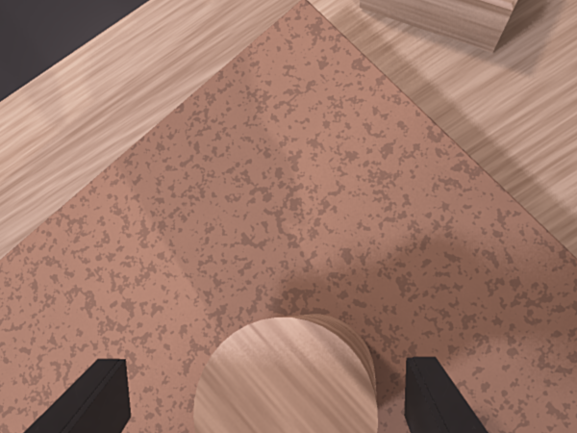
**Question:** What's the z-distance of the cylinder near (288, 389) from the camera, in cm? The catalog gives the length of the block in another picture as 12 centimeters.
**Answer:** 10.1 cm.

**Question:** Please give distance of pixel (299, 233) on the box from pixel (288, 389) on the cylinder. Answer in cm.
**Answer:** 7.8 cm.

